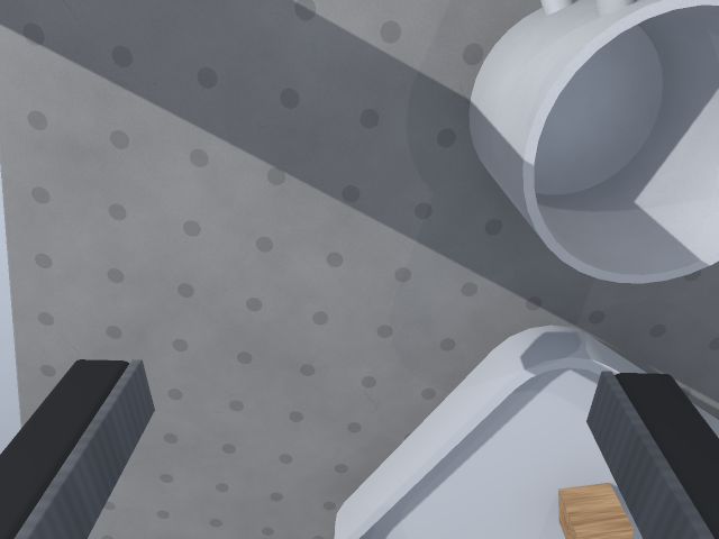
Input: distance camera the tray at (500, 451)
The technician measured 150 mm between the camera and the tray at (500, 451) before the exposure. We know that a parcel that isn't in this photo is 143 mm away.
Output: 150 mm
